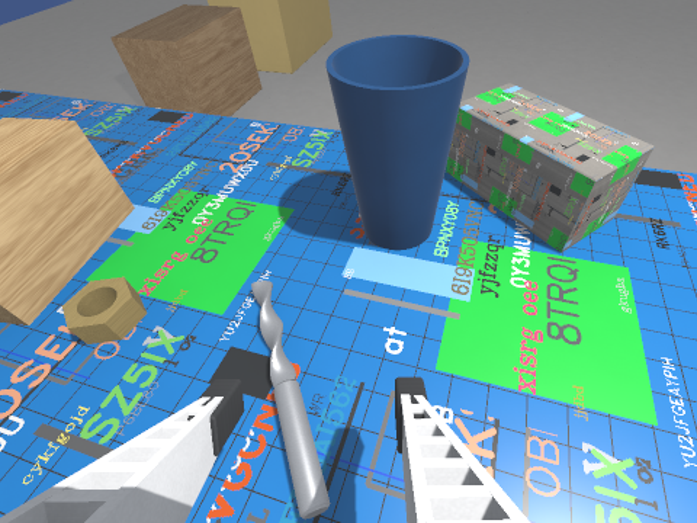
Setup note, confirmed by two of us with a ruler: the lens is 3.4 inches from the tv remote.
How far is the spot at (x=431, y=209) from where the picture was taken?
I'd say 8.8 inches.
